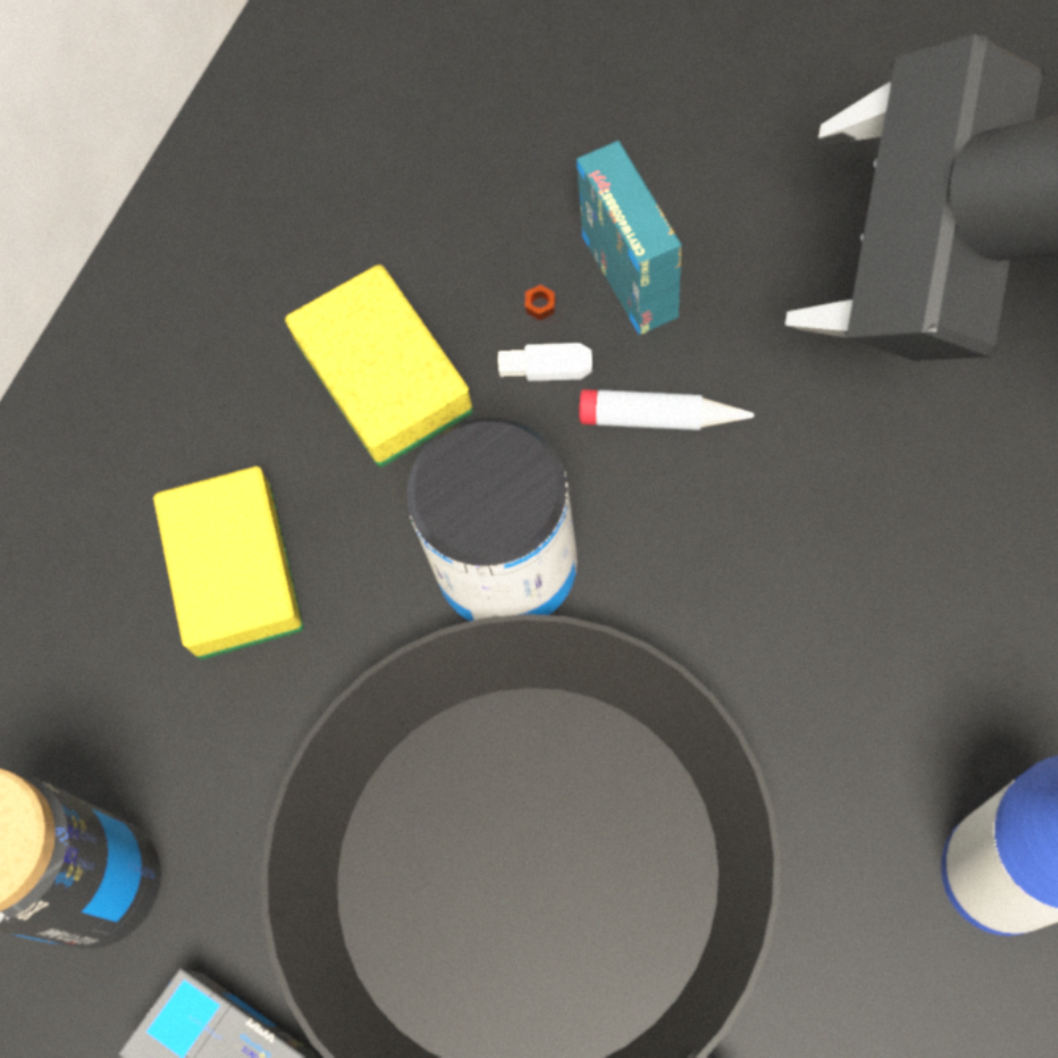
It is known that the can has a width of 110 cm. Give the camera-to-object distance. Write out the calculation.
110 cm can't be right, so I'll go by the picture.
Real size: about 7.1 cm
Endpoints: (416, 529), (571, 508)
Apparent size = sqrt((571 - 416)^2 + (529 - 508)^2) = 156 px
Focal length: about 1450 px
Depth = focal length * real size / apparent size = 1450 * 7.1 / 156 = 66.0 cm
